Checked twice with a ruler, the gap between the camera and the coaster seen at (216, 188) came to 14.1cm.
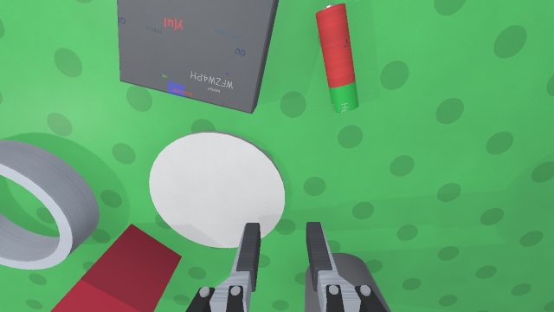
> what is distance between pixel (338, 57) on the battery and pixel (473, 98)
The segment joining pixel (338, 57) on the battery and pixel (473, 98) has a length of 8cm.
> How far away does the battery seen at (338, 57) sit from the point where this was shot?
Measured from the camera, the battery seen at (338, 57) is 10cm away.
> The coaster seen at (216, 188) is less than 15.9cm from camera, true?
Yep.
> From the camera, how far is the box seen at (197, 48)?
In camera coordinates, the box seen at (197, 48) has a depth of 9.2cm.
